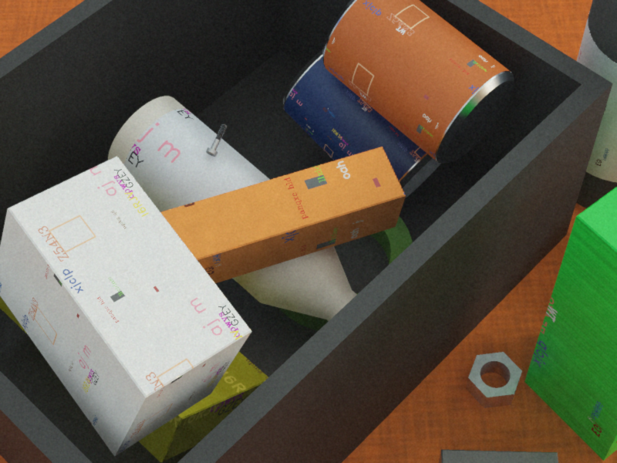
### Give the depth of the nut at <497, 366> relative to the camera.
The nut at <497, 366> sits 77.8 cm from the camera.

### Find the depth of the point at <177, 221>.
Along the camera's viewing axis, the point at <177, 221> is 68.7 cm out.

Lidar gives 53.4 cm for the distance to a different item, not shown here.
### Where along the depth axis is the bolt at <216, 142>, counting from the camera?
The camera sees the bolt at <216, 142> at a depth of 76 cm.

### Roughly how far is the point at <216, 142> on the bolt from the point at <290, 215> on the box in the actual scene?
Measured in 3D, the distance from the point at <216, 142> on the bolt to the point at <290, 215> on the box is 9.7 cm.

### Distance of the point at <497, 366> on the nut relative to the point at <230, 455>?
The distance from the point at <497, 366> on the nut to the point at <230, 455> is 25.9 cm.

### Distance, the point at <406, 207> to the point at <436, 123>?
As the crow flies, the point at <406, 207> to the point at <436, 123> is 16 cm.

